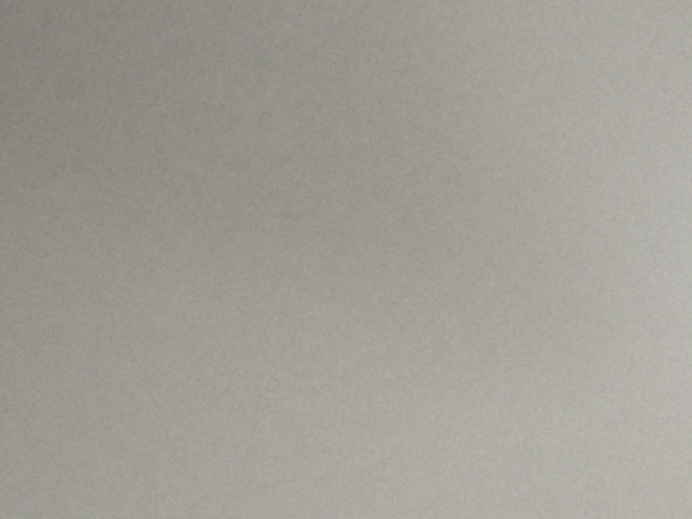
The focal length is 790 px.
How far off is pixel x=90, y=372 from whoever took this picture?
The scene depth at pixel x=90, y=372 is 12.7 centimetres.
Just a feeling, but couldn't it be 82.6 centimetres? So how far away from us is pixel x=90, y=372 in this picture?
The distance from the camera to pixel x=90, y=372 is 12.7 centimetres.
